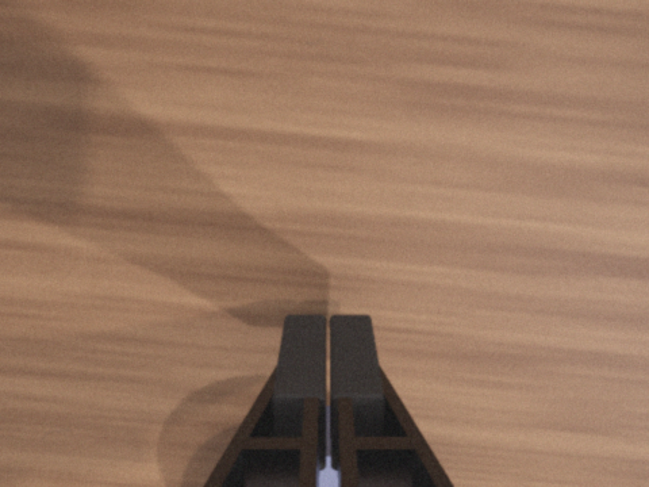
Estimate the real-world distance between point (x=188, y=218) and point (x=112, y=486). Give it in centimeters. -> 9.9 cm
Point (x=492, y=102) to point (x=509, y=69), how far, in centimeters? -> 0.7 cm
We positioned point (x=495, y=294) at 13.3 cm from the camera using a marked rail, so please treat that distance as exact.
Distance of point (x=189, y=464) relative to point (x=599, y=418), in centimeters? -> 13 cm
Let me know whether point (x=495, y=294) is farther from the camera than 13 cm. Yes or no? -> Yes
